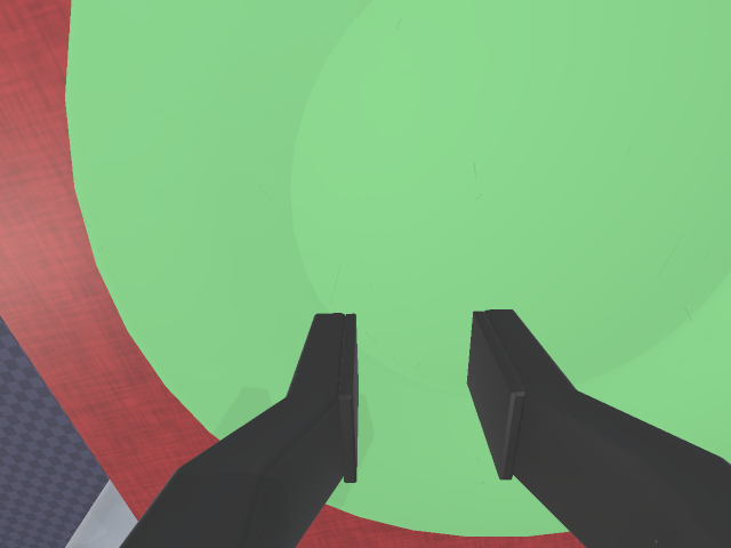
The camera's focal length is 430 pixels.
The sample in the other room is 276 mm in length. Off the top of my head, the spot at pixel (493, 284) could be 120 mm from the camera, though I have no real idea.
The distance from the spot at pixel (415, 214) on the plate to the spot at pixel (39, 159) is 117 mm.
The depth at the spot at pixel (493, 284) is 144 mm.
